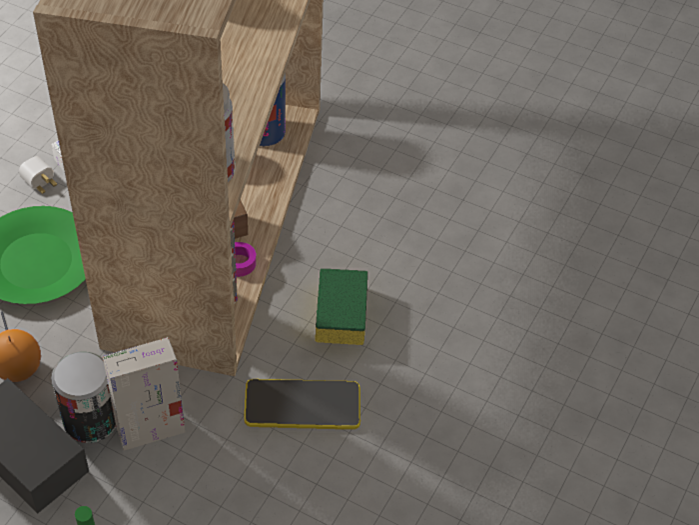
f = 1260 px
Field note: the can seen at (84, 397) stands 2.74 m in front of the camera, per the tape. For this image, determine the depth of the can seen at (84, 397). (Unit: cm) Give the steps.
Depth: about 274.0 cm (from the question)
So the depth is 274.0 cm.
